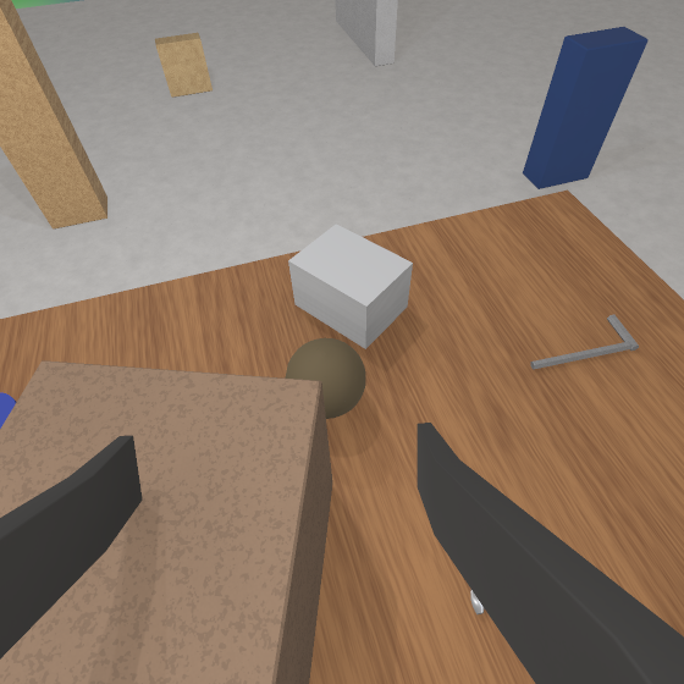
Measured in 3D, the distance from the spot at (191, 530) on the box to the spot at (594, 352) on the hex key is 25 cm.
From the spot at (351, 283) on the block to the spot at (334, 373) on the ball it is 6 cm.
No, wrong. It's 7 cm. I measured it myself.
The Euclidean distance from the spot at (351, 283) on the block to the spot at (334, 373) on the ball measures 7 cm.
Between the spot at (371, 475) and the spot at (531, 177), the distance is 218 cm.
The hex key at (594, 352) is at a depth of 30 cm.
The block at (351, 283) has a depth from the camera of 29 cm.
